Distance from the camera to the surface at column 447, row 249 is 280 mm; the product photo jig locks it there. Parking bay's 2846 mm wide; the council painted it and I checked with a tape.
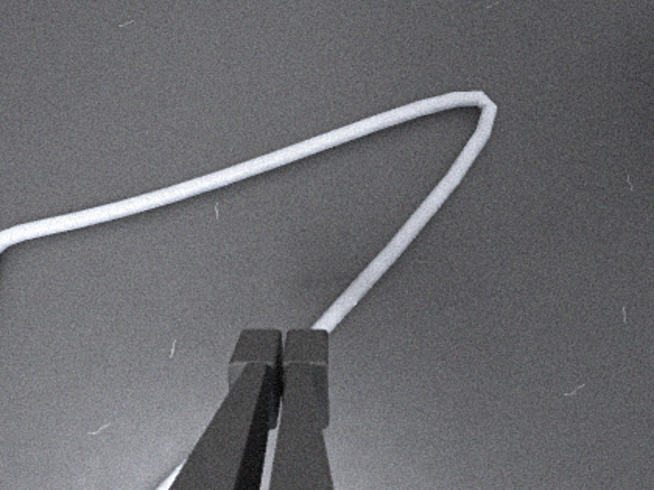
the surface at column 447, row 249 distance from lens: 280 mm.
